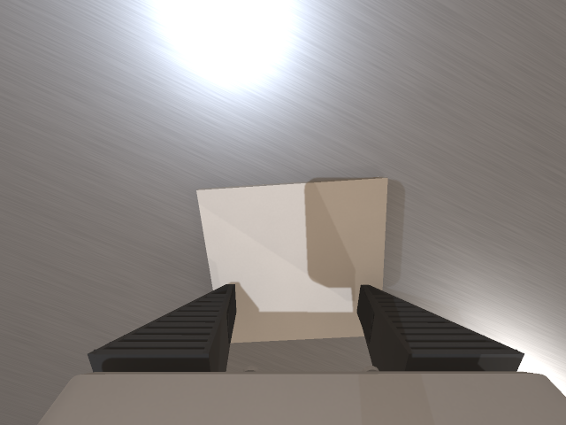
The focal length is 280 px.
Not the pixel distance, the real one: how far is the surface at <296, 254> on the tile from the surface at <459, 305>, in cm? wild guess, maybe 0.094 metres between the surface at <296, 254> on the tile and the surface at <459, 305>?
8.9cm
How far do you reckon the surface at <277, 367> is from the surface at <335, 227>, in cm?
9cm
